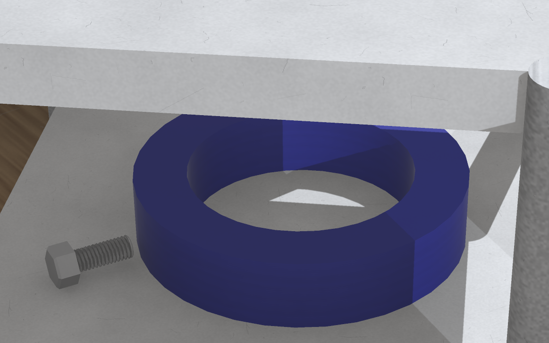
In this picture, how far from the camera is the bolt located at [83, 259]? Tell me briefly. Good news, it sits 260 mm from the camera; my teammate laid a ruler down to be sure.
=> 260 mm.
